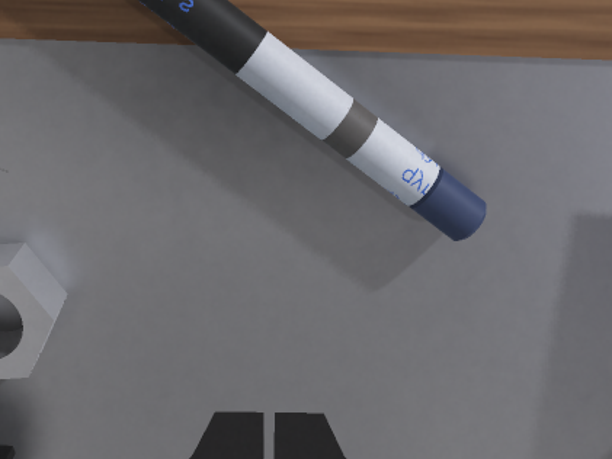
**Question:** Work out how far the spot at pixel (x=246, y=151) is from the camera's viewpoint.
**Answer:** 18.3 cm.

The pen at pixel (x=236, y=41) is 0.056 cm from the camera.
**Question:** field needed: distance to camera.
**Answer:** Roughly 16.4 cm. The 0.056 cm figure must have the wrong number or unit.

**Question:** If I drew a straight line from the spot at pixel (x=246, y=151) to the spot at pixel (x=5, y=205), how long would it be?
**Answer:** 5.3 cm.

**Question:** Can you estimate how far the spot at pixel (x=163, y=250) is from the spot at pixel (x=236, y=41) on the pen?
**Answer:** 5.1 cm.

